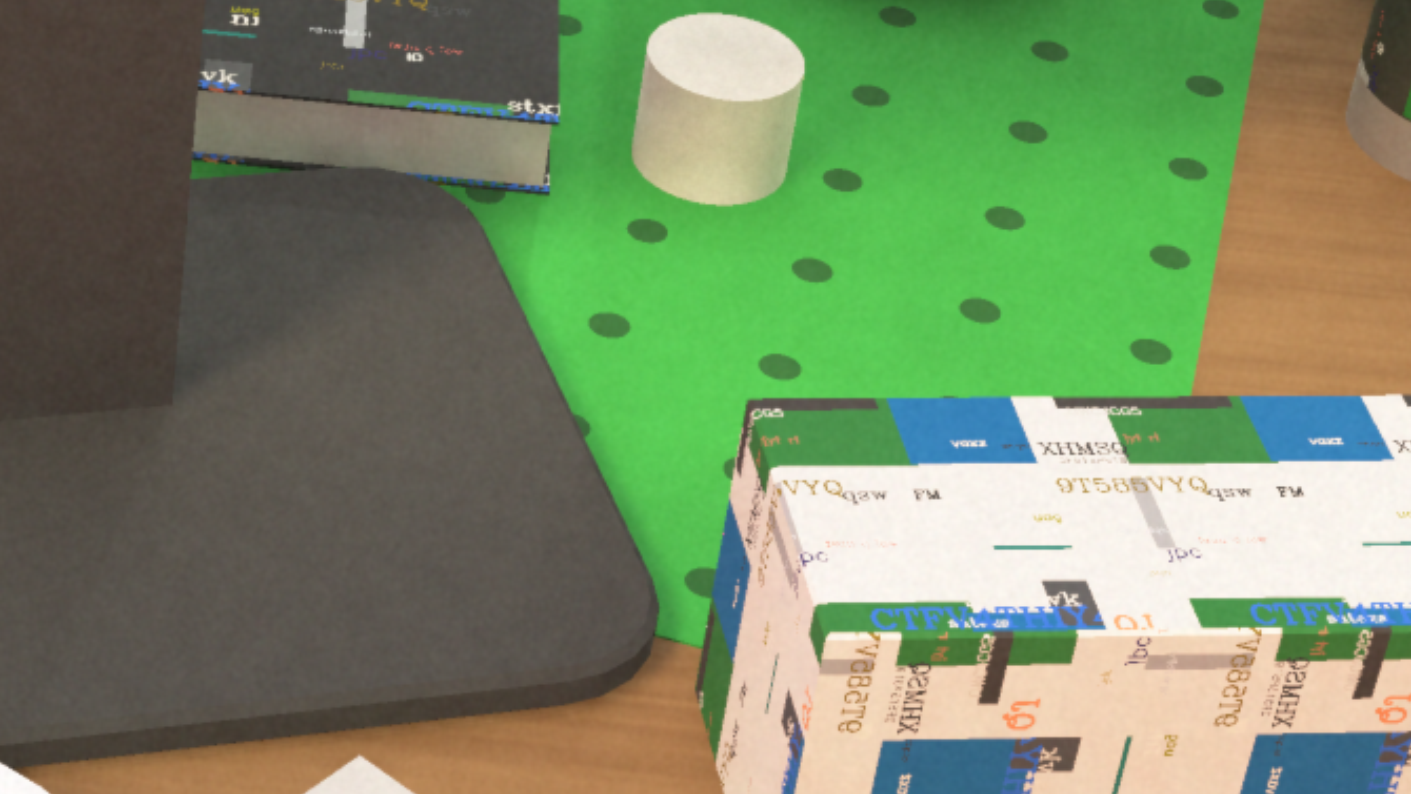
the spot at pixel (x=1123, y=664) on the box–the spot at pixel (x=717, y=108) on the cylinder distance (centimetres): 23.1
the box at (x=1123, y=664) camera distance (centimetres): 68.9
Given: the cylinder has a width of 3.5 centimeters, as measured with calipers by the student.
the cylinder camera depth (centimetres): 89.5
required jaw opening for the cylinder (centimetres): 3.5
